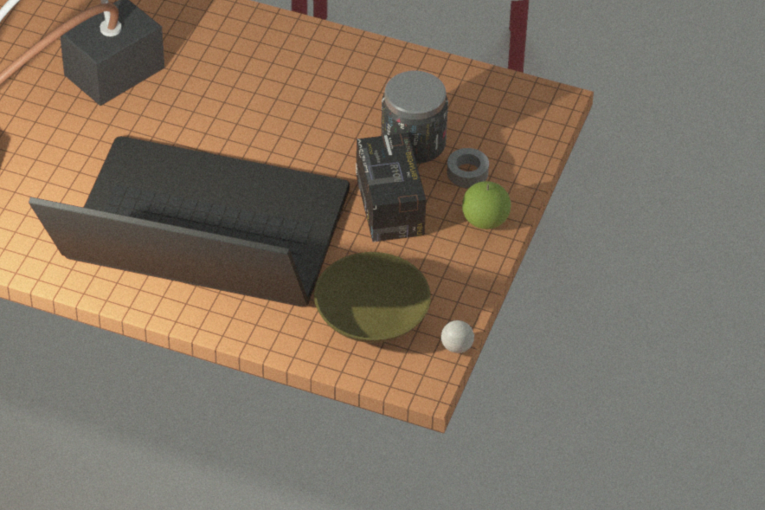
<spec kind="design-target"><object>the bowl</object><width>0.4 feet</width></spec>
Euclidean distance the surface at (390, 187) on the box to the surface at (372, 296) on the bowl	0.5 feet
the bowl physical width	0.5 feet
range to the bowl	10.2 feet
